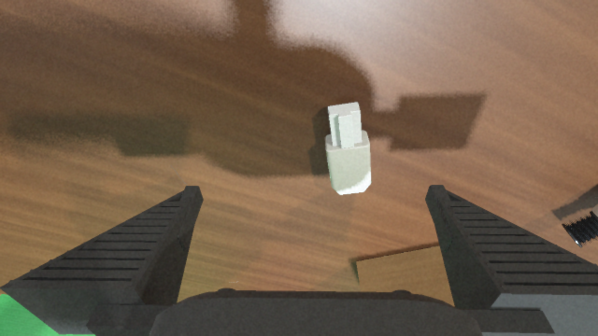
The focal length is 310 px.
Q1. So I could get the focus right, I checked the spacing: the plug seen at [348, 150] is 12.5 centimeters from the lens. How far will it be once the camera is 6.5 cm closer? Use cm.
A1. It works out to 6 cm.

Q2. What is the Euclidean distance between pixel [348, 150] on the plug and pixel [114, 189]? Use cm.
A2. Straight line: 11.7 cm.

